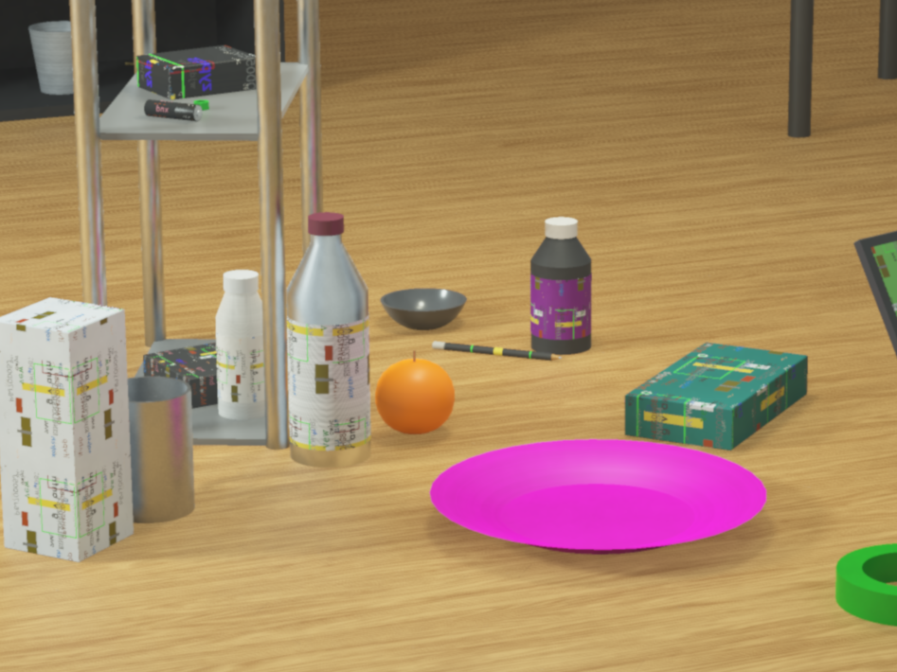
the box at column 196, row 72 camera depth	2.73 meters.
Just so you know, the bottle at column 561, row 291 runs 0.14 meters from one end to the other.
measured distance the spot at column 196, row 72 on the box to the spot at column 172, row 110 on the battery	0.11 meters.
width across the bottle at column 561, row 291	0.06 meters.
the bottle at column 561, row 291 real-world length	0.14 meters.
